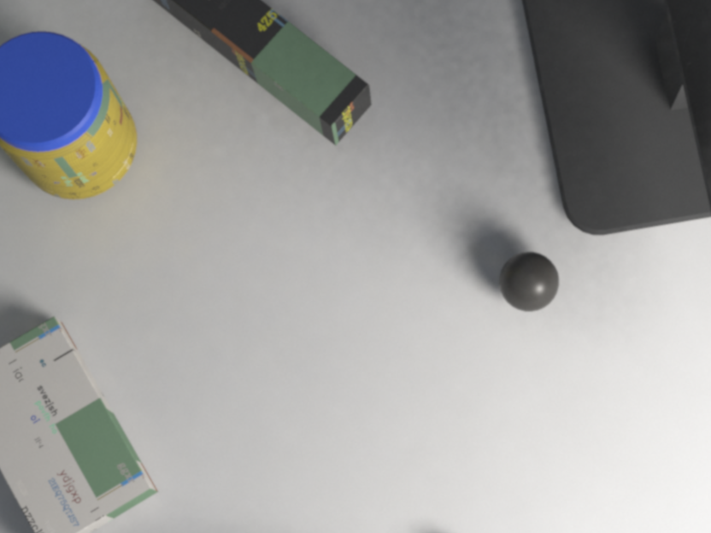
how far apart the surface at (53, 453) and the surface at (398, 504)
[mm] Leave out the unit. 241
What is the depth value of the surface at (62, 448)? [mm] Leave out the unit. 1069
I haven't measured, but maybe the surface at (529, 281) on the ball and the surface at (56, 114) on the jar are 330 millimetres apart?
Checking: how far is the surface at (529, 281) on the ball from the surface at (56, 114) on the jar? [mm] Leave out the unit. 338
